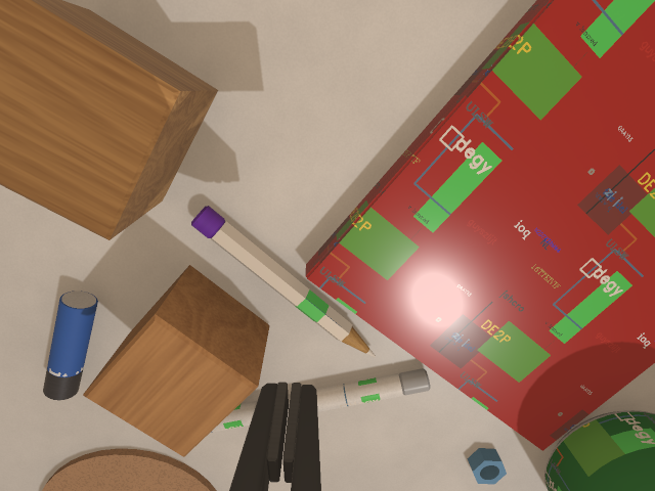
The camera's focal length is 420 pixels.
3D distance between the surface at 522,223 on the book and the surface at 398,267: 0.051 meters.
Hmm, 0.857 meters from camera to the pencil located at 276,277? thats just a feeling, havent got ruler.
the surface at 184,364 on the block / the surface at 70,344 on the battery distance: 0.067 meters.
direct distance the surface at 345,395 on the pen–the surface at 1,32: 0.18 meters.
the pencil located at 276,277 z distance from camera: 0.176 meters.
